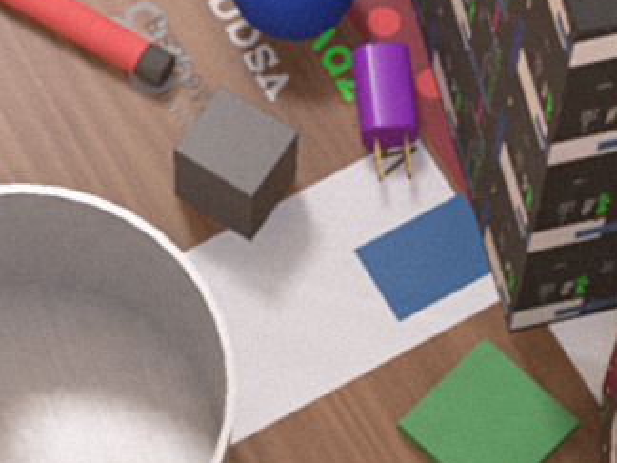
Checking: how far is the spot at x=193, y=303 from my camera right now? 1.32 metres
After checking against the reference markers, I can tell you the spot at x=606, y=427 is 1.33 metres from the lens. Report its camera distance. 1.33 metres
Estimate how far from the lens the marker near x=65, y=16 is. 1.41 metres
